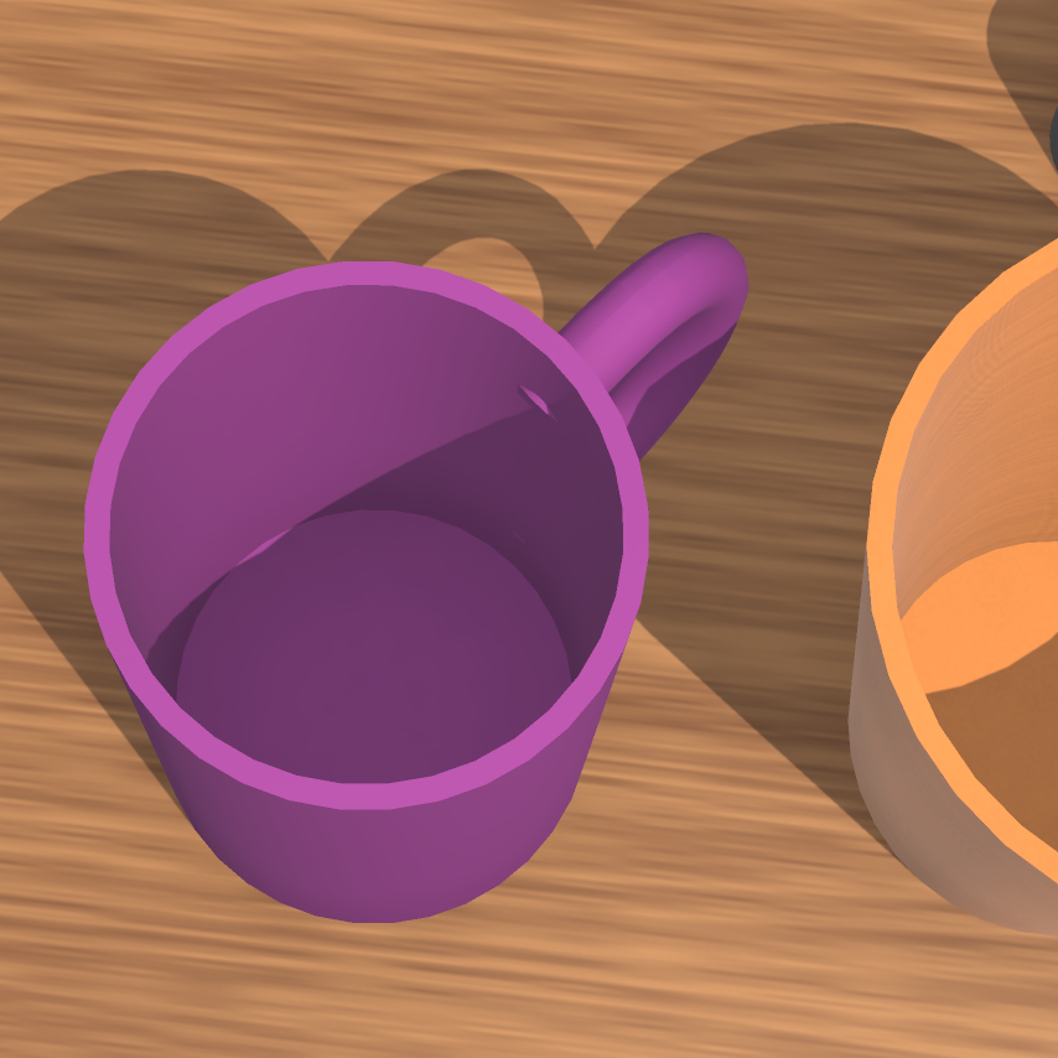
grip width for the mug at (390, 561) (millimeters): 66
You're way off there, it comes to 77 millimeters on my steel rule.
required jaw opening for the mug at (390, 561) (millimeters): 77
